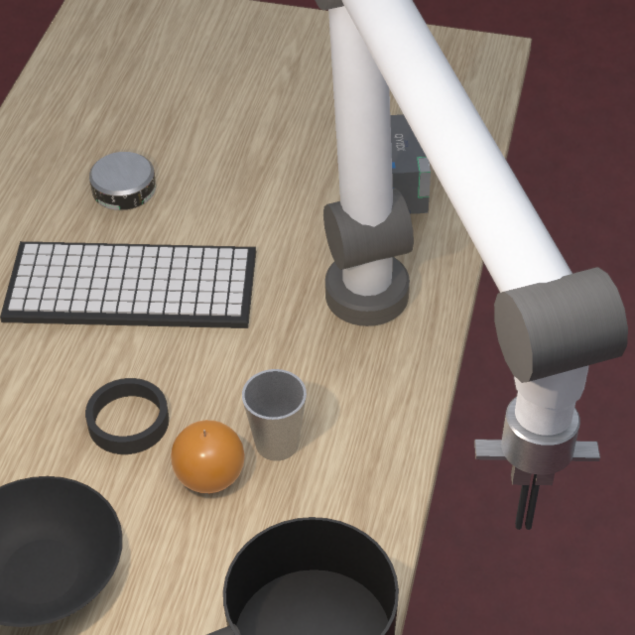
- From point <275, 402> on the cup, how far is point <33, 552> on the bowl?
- I'd say 0.31 m.
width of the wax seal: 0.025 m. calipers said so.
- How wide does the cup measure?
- Approximately 0.06 m.
